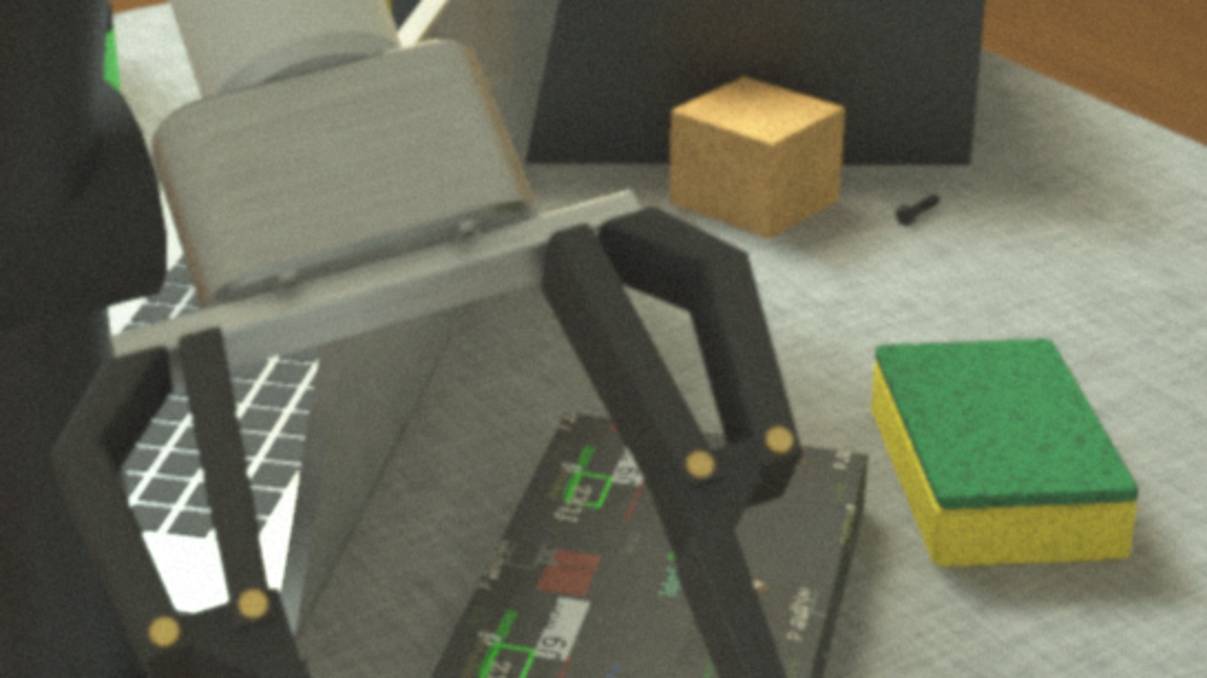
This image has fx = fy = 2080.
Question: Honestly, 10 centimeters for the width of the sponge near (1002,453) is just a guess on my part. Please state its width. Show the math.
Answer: Depth ~ 79.6 cm
Edges: (889, 456), (1114, 447)
Apparent span = sqrt((1114 - 889)**2 + (456 - 447)**2) = 225 px
Physical span = depth * apparent span / focal length = 79.6 * 225 / 2080 = 8.6 cm
